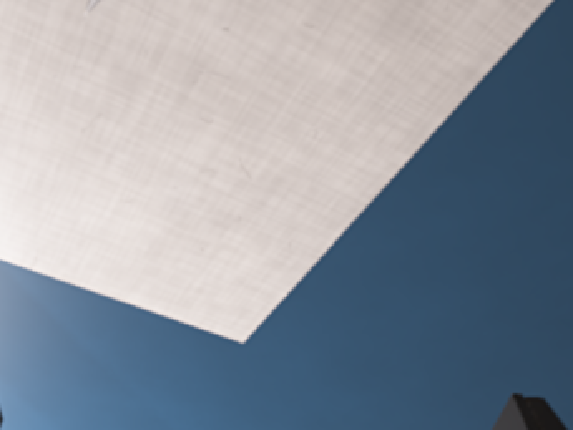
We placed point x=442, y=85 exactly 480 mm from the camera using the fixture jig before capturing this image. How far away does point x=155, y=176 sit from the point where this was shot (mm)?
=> The distance between the lens and point x=155, y=176 is 512 mm.
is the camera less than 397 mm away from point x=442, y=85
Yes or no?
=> No
